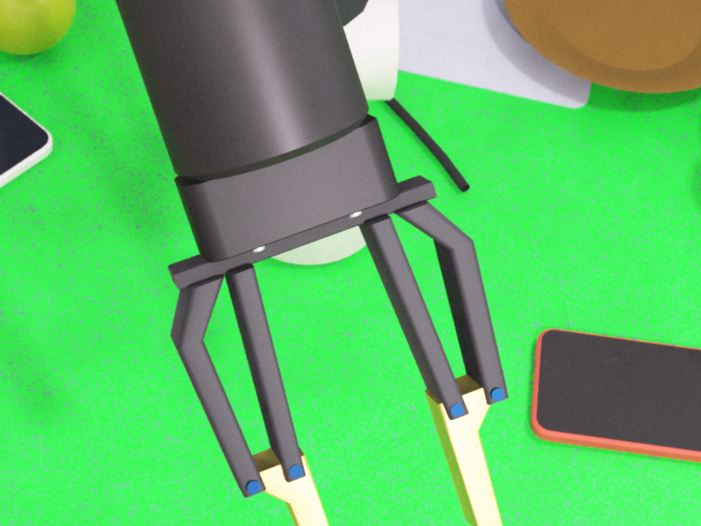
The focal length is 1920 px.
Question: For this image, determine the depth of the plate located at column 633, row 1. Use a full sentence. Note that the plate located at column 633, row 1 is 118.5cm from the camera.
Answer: The plate located at column 633, row 1 sits 118.5cm from the camera.

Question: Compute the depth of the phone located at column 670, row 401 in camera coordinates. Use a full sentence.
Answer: In camera coordinates, the phone located at column 670, row 401 has a depth of 99.3cm.

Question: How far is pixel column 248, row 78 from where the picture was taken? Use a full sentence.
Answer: In camera coordinates, pixel column 248, row 78 has a depth of 59.6cm.

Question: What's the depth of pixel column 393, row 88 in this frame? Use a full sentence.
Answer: The camera depth at pixel column 393, row 88 is 95.2cm.

